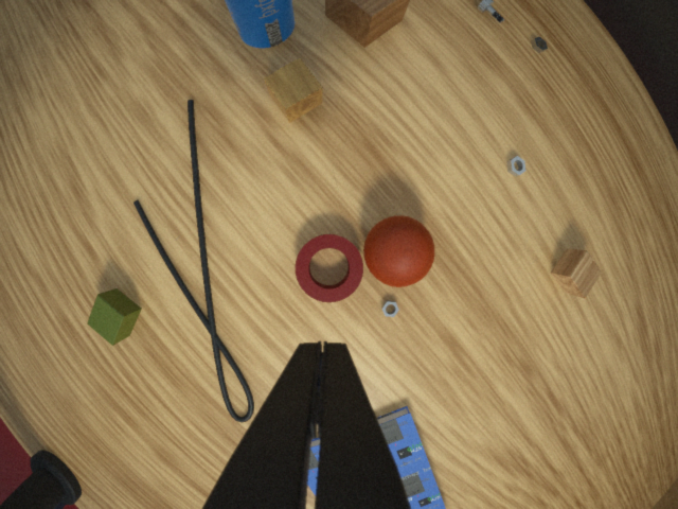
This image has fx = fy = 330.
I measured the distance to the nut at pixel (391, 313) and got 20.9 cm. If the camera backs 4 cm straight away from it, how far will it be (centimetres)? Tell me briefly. It works out to 24.9 cm.
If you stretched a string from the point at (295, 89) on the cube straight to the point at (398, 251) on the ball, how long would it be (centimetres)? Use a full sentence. Between the point at (295, 89) on the cube and the point at (398, 251) on the ball, the distance is 10.9 cm.
